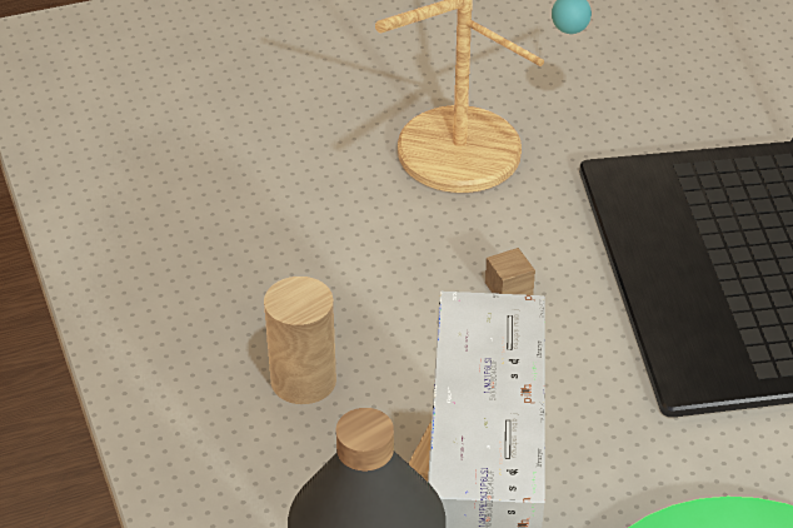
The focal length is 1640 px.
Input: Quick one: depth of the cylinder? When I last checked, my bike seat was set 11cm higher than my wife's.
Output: 121.9cm
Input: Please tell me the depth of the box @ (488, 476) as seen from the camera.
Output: 97.2cm
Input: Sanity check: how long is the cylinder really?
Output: 10.1cm
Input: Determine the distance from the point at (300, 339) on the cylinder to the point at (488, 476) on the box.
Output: 29.8cm
